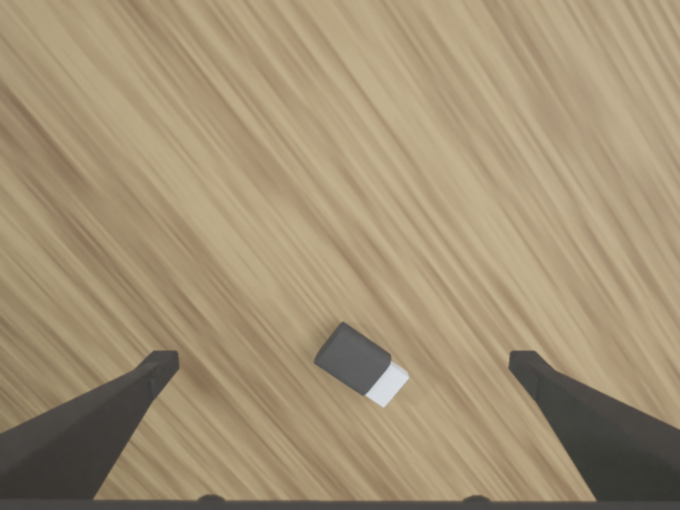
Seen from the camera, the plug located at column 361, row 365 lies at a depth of 19.8 cm.
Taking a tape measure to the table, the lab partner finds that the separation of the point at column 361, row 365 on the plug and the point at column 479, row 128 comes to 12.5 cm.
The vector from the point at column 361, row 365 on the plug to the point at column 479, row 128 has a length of 12.5 cm.
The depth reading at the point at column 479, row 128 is 18.4 cm.
